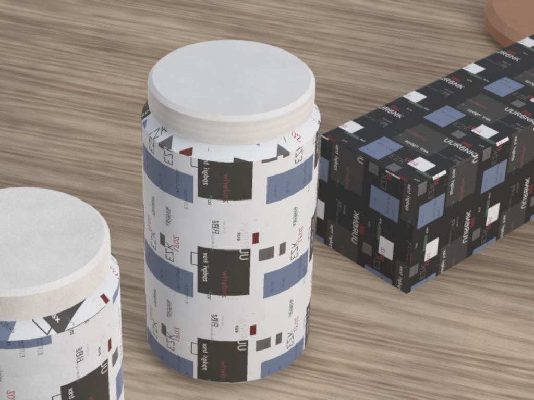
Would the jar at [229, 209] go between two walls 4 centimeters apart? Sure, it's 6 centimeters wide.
Nope.
